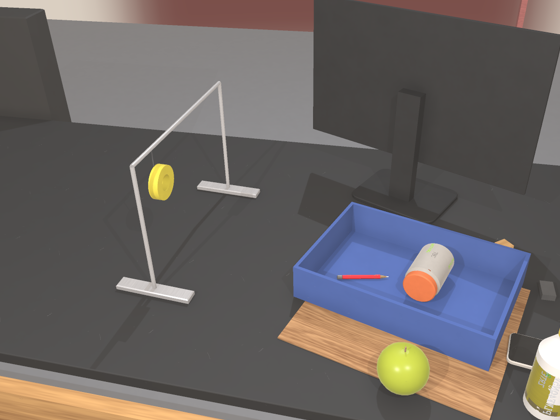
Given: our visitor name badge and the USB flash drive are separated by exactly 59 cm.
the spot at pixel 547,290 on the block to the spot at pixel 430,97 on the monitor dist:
46.6 cm
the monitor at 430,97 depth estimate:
129.3 cm
